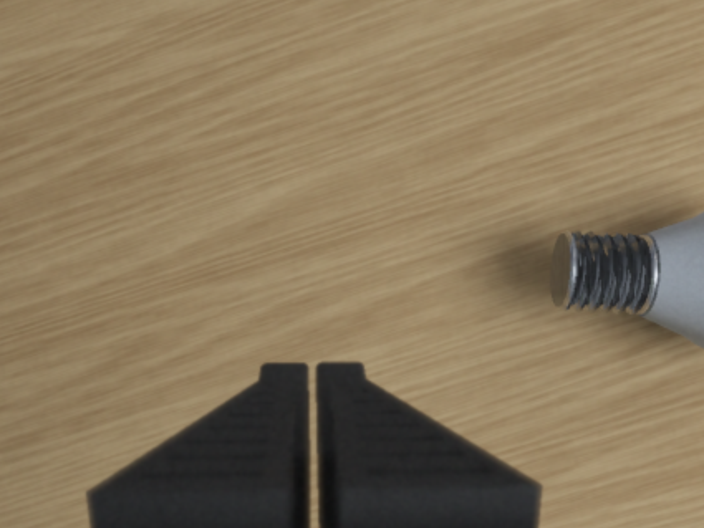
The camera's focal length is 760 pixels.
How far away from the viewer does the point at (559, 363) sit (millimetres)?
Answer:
266 millimeters
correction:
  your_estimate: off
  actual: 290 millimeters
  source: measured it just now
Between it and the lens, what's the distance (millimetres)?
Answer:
290 millimeters
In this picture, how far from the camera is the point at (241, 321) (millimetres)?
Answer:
292 millimeters
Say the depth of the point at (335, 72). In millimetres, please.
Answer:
302 millimeters
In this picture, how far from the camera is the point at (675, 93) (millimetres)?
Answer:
301 millimeters
